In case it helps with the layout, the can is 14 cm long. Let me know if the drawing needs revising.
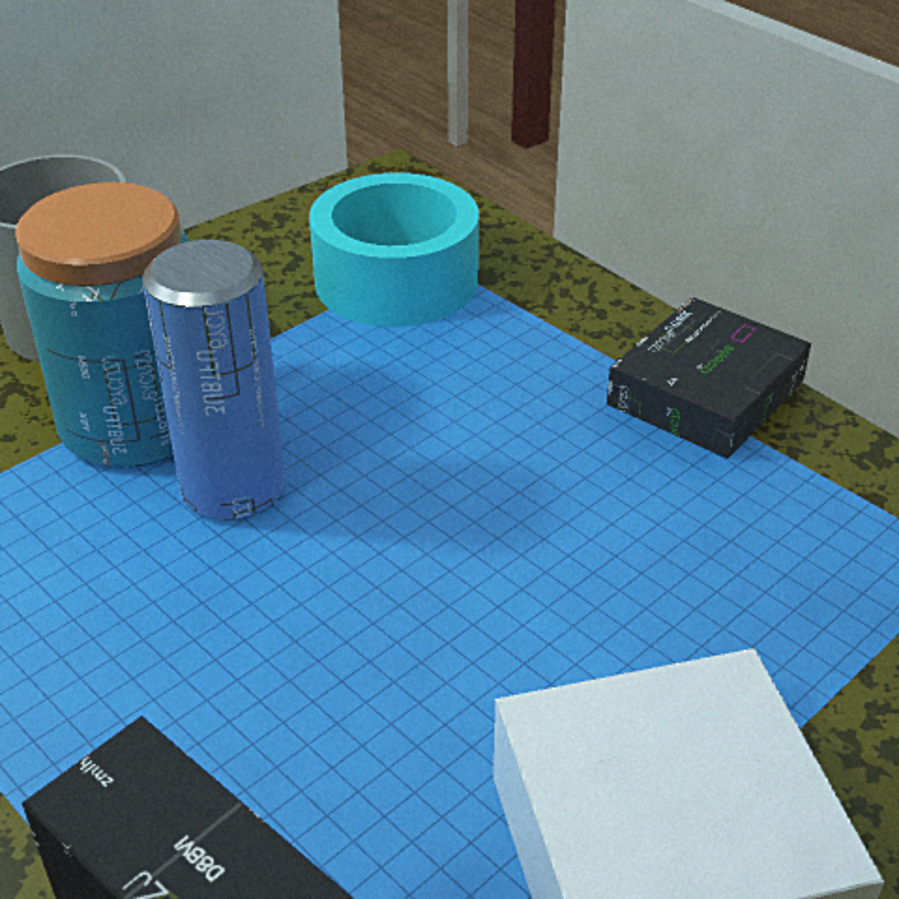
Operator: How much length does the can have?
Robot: 14 cm
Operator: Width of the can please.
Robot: 5.1 cm
